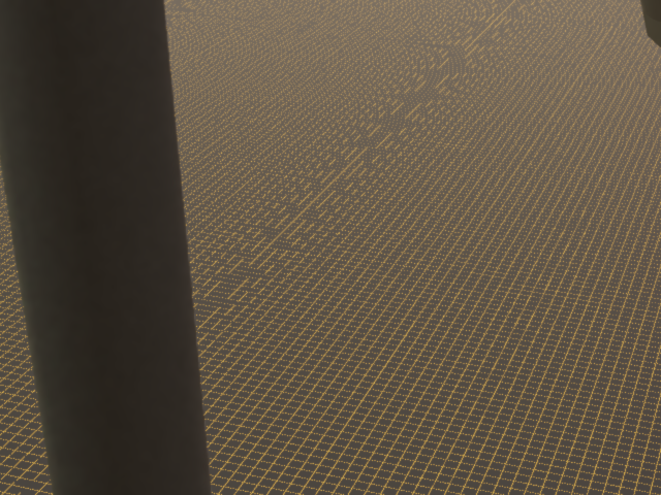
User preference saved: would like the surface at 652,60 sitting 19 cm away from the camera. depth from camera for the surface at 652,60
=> I'd say 239.8 cm.
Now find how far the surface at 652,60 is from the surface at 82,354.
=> Looks like 201.1 cm.
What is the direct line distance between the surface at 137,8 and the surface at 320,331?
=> Estimated: 96.1 cm.
